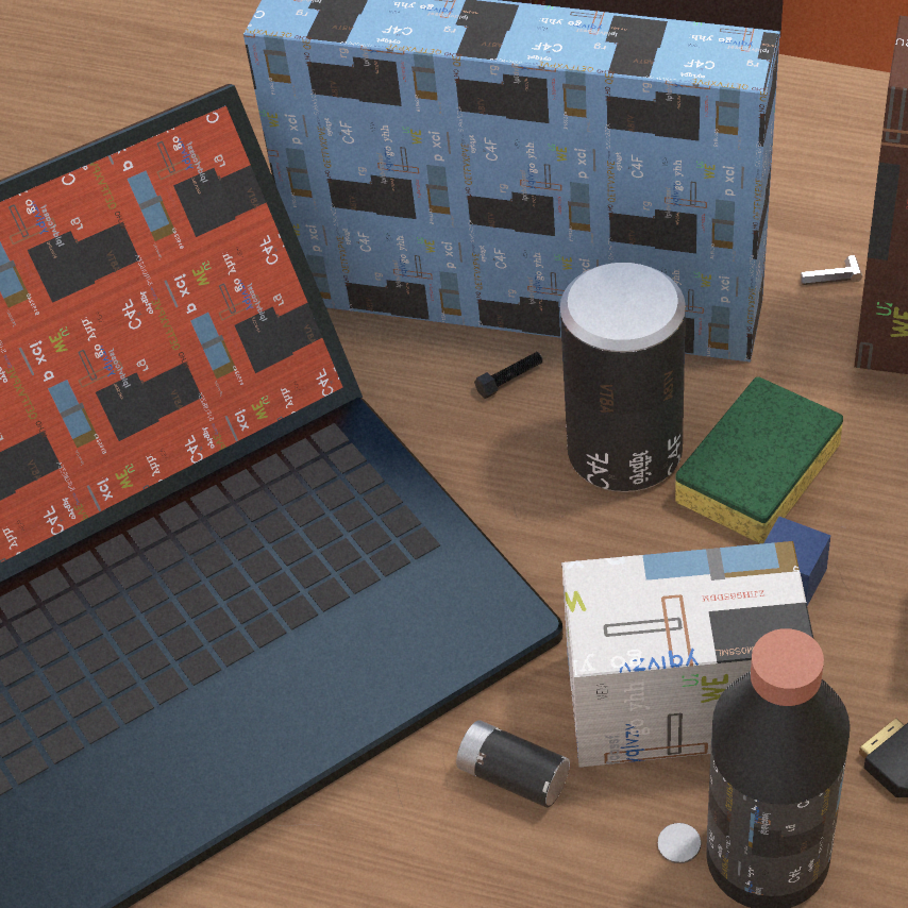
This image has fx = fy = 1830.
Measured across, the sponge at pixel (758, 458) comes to 6.3 cm.
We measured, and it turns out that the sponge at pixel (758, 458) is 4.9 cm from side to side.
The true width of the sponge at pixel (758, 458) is 4.9 cm.
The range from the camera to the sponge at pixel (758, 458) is 79.1 cm.
